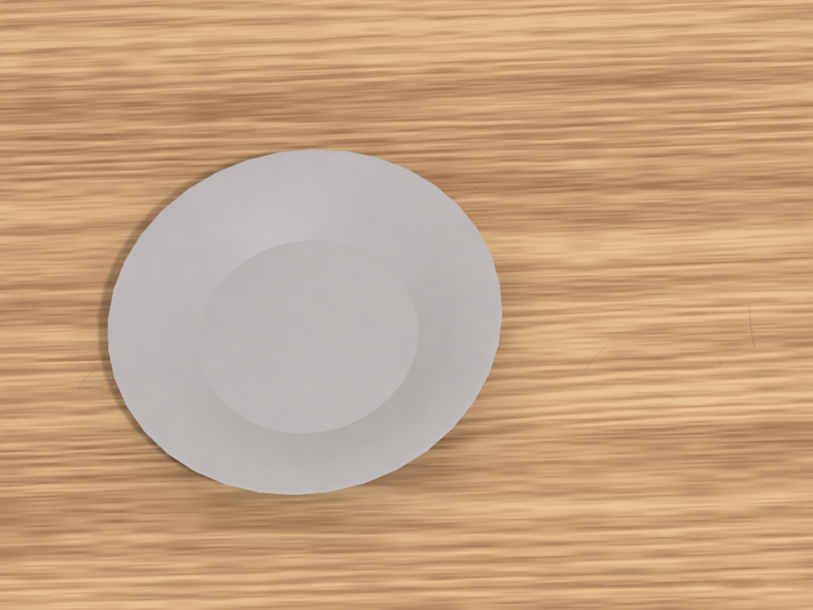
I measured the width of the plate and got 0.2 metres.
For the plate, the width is 0.2 metres.
